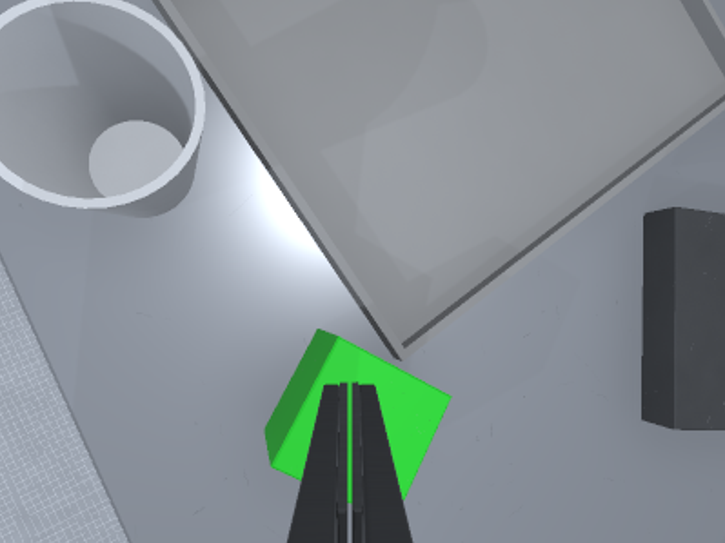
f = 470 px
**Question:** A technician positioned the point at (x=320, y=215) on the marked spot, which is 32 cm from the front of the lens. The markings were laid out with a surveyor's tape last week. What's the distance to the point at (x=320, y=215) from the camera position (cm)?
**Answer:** 32 cm

